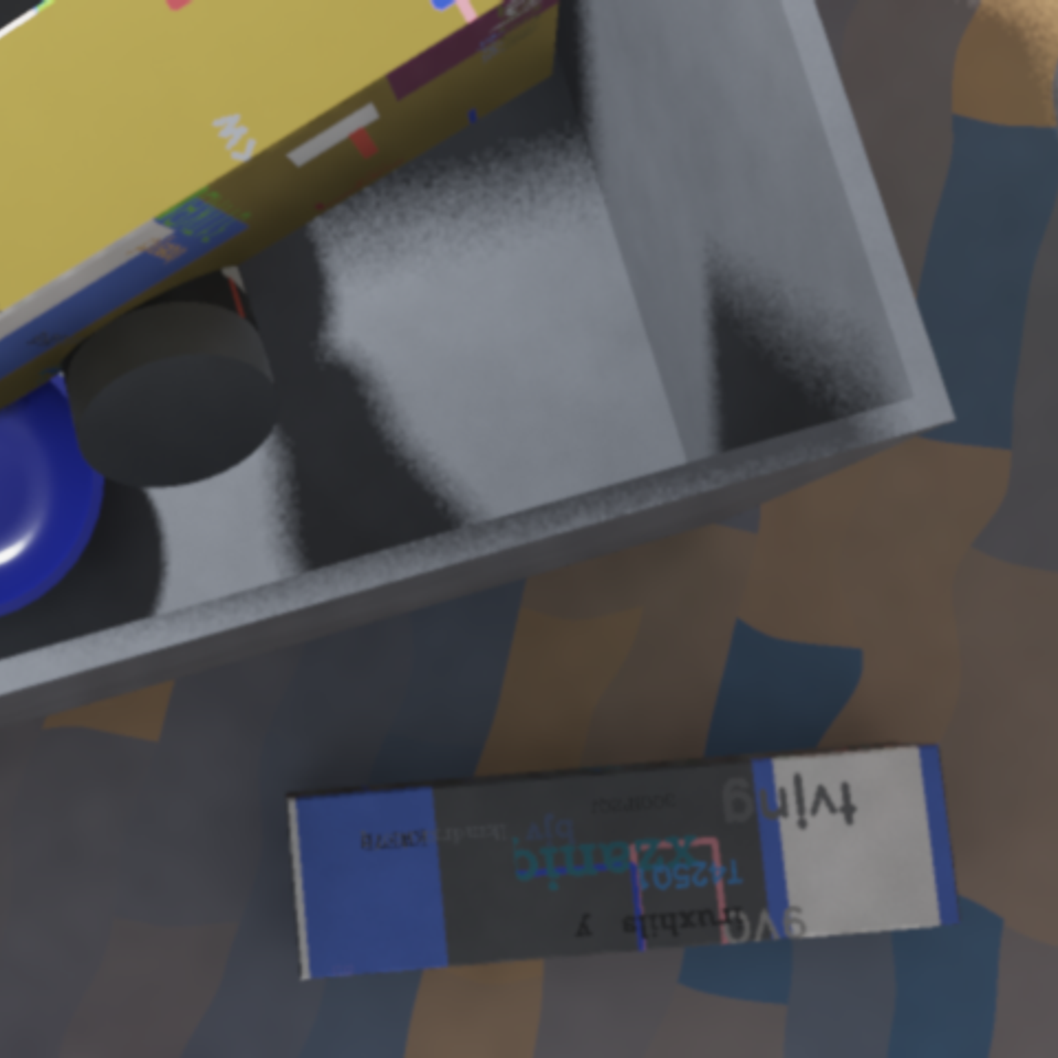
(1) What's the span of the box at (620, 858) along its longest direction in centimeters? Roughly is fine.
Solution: 18 centimeters
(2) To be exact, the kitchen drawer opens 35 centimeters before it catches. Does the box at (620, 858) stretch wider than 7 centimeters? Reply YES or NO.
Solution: NO
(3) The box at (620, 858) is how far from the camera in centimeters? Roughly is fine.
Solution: 44 centimeters
